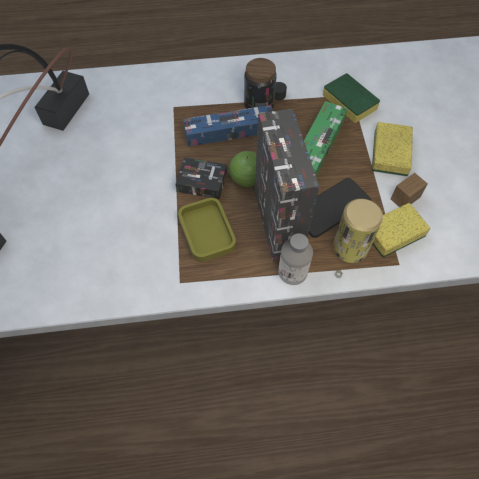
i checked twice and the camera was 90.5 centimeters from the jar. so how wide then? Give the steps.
Depth: about 90.5 cm, as given
Edges: (244, 83), (275, 83)
Size in pixels = 275 - 244 = 31 px
Focal length: about 510 px
Actual size = depth * size in pixels / focal length = 90.5 * 31 / 510 = 5.5 cm
